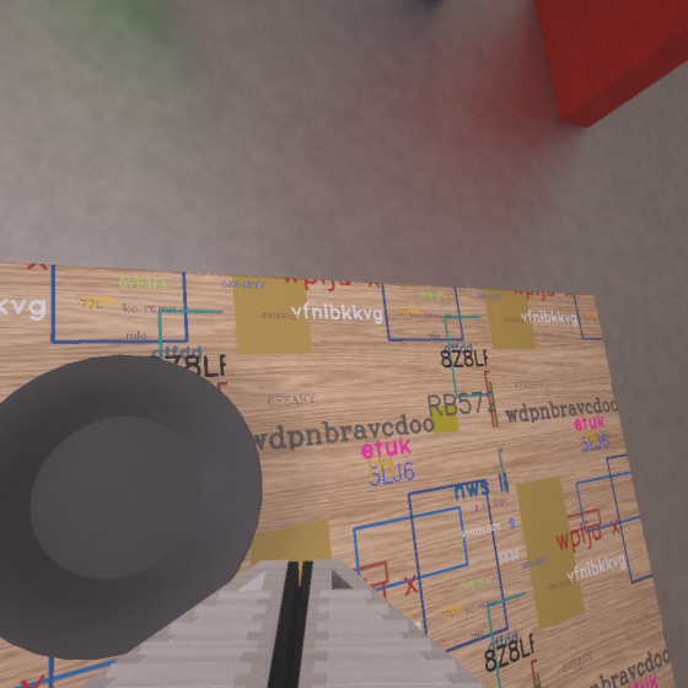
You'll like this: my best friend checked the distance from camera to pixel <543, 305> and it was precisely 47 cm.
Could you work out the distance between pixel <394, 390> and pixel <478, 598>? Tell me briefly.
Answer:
16.8 cm
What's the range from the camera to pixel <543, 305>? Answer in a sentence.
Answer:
It's 47 cm away.
